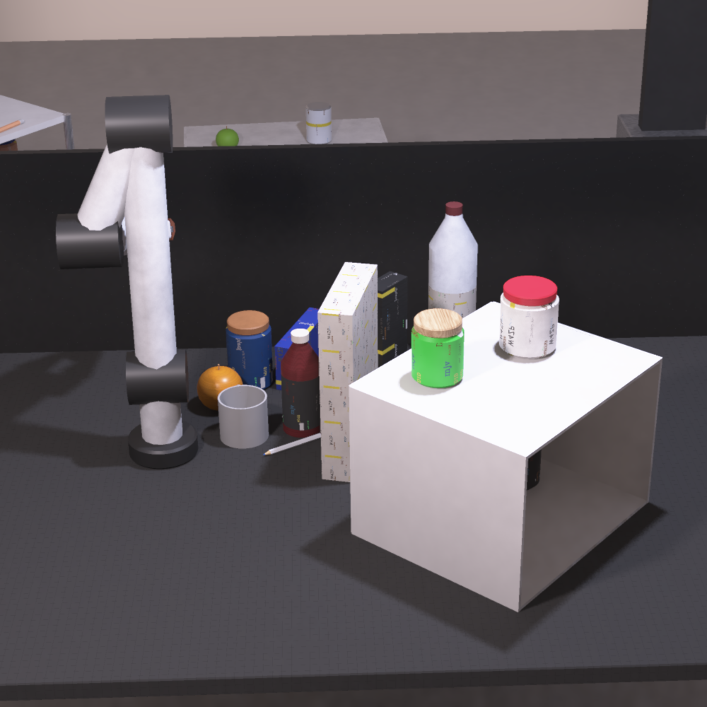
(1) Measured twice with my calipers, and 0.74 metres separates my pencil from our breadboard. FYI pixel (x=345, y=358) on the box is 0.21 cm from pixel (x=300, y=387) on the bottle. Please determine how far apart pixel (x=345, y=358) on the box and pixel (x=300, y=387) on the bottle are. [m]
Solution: I think there's been a mix-up: it looks like 0.21 metres, not 0.21 cm.
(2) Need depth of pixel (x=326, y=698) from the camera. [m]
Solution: 2.9 metres
